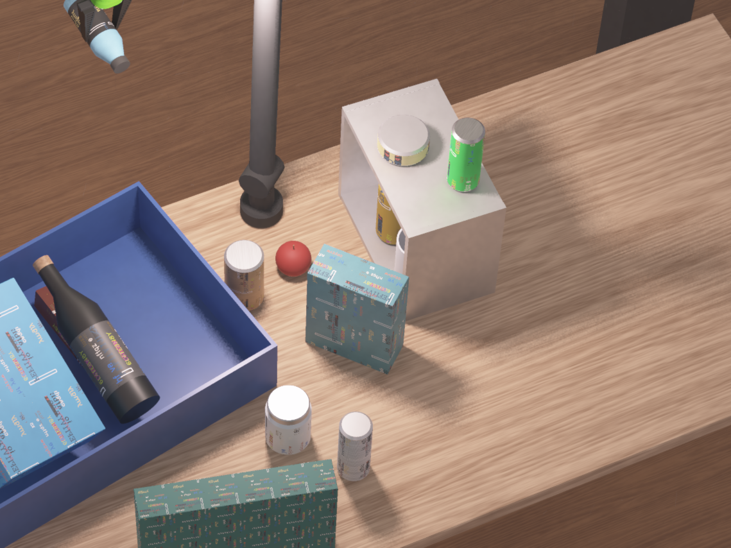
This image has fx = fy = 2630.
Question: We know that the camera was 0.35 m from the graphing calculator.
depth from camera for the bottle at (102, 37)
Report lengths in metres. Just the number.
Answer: 4.29

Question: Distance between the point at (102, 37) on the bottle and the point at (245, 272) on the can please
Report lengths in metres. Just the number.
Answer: 0.45

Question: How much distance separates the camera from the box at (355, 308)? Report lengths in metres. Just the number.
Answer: 4.21

